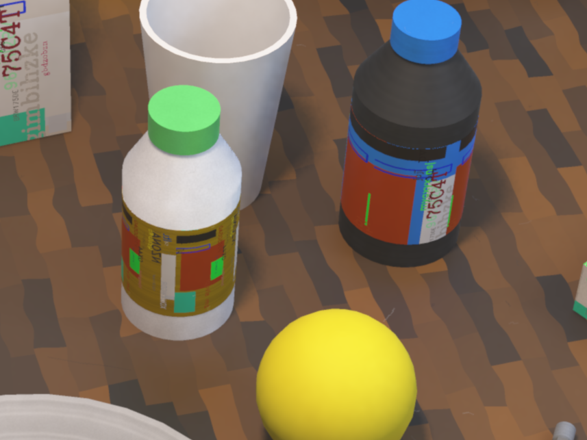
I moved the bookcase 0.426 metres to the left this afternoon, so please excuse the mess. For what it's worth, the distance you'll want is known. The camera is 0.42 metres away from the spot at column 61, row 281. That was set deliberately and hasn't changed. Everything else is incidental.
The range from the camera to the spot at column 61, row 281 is 0.42 metres.
